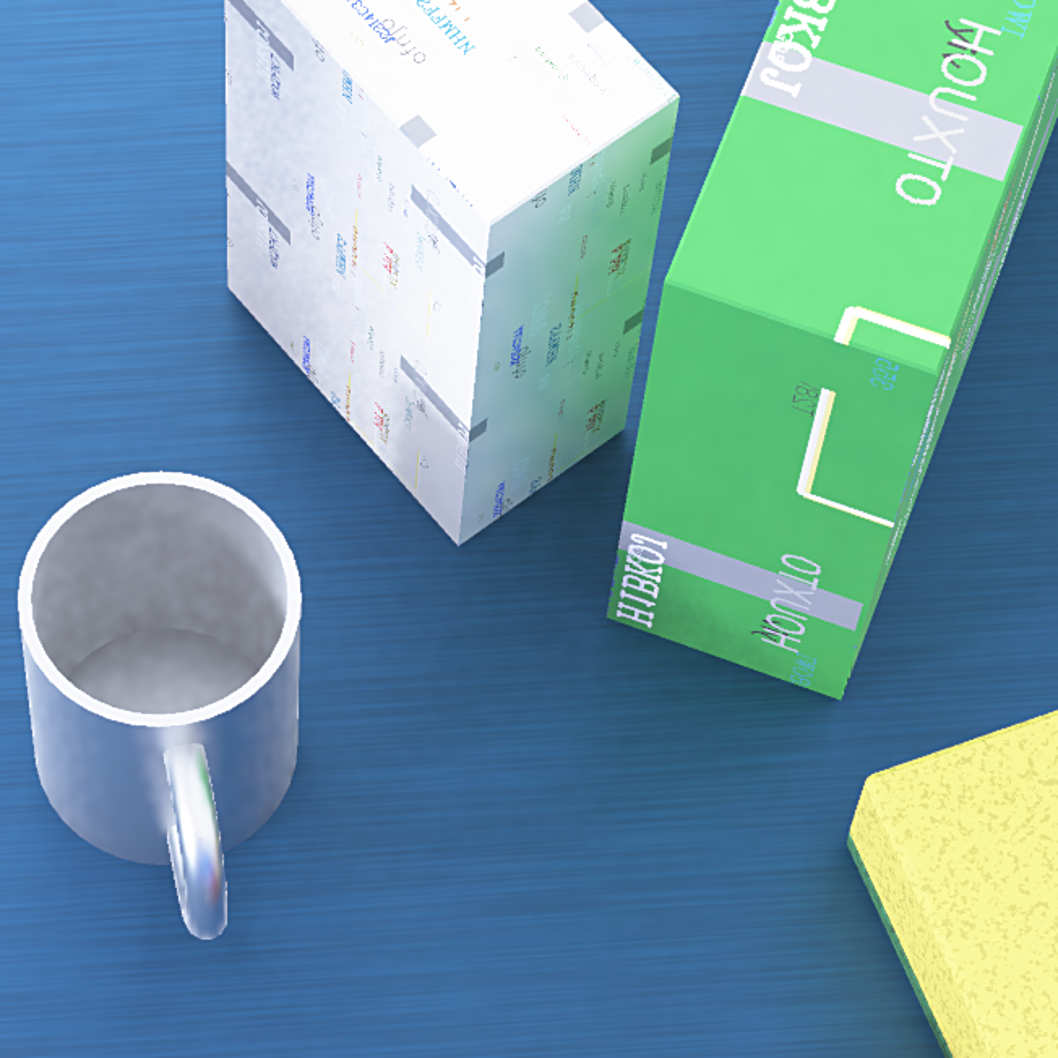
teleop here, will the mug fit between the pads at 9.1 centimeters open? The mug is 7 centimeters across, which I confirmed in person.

yep

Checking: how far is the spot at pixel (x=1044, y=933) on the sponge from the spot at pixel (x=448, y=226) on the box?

24 centimeters

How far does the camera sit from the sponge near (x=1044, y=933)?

111.9 centimeters

